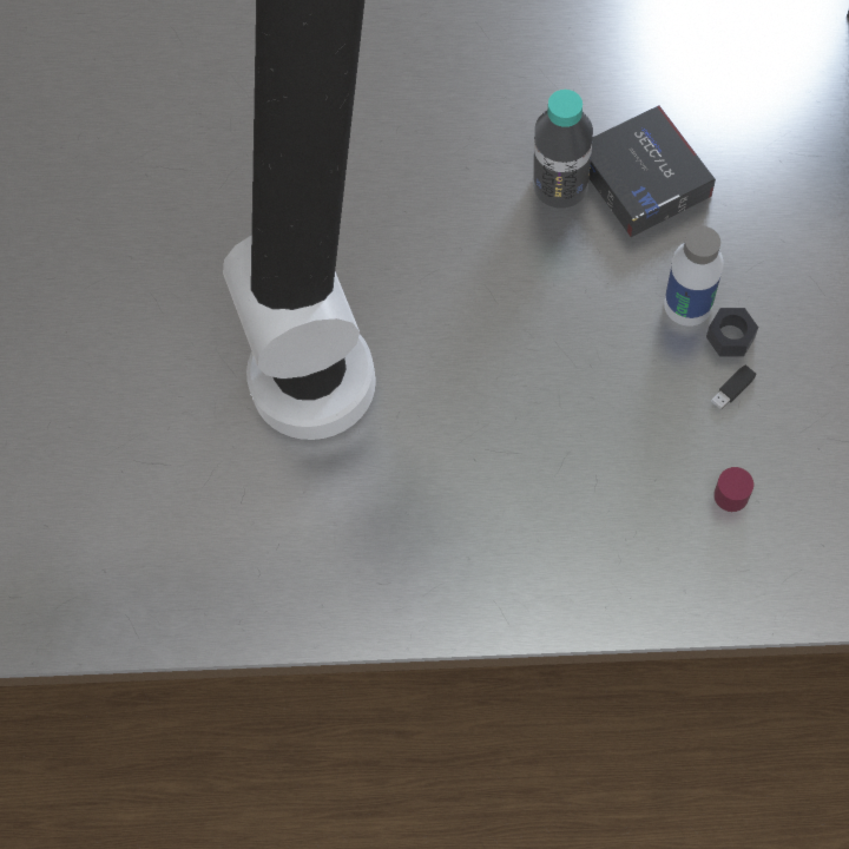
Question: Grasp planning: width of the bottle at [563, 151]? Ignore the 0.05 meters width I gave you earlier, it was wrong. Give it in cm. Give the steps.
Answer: Depth ≈ 127.1 cm
Opposite edges: (535, 148), (591, 150)
Size in pixels = √((591 − 535)² + (150 − 148)²) = 56 px
Focal length ≈ 1440 px
Real size = depth × size in pixels / focal length = 127.1 × 56 / 1440 = 4.9 cm
